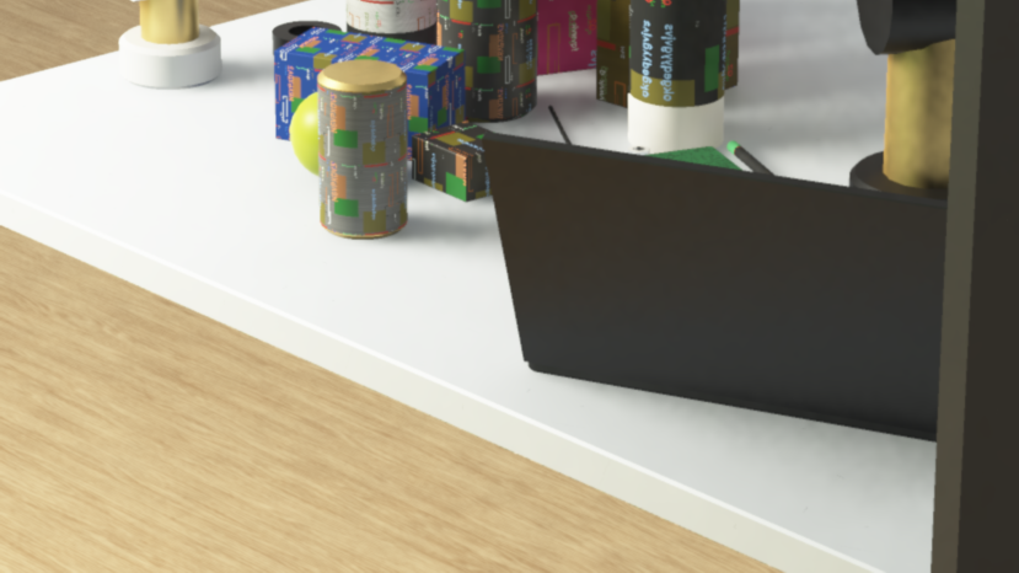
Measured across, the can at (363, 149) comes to 0.06 m.
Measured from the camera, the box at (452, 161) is 2.91 m away.
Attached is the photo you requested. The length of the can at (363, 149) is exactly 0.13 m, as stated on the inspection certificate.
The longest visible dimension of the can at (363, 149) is 0.13 m.
